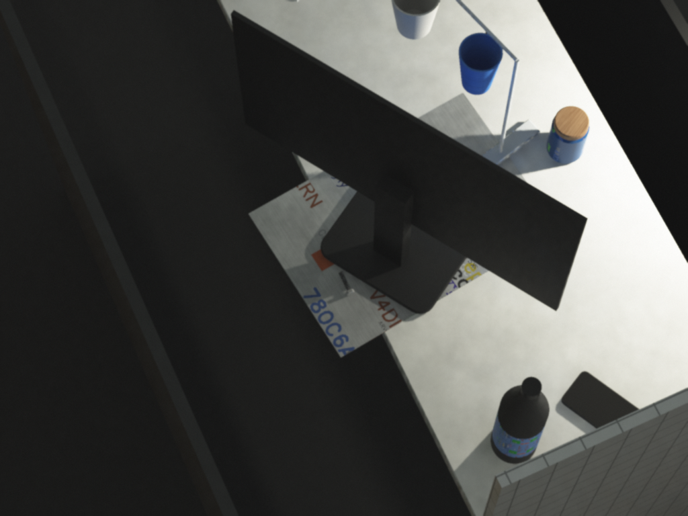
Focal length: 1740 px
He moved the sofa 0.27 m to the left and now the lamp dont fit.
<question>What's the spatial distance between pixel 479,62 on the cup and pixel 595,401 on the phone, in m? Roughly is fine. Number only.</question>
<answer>0.6</answer>
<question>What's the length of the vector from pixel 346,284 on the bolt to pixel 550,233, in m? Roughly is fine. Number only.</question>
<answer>0.5</answer>
